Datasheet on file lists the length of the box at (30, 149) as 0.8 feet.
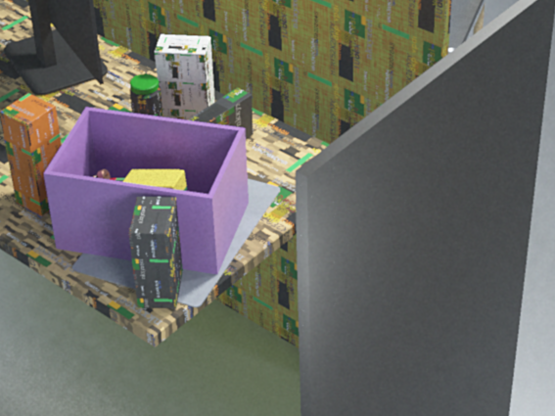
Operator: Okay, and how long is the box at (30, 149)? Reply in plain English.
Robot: According to the information above, 0.8 feet.
